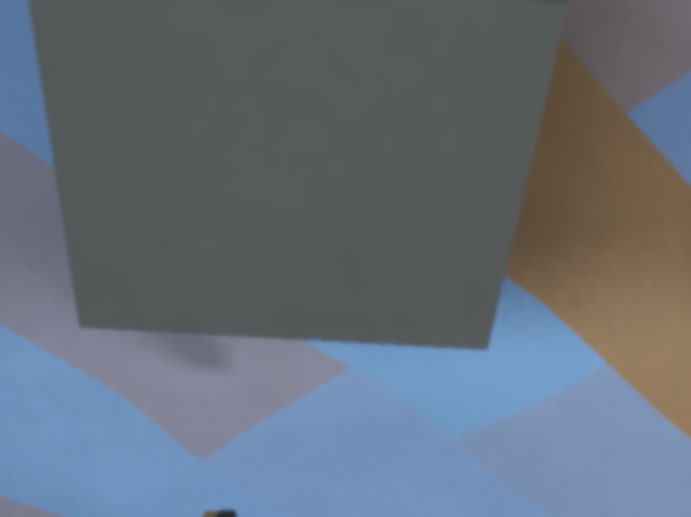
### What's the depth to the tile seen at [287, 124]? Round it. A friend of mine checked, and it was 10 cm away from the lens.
10 cm.

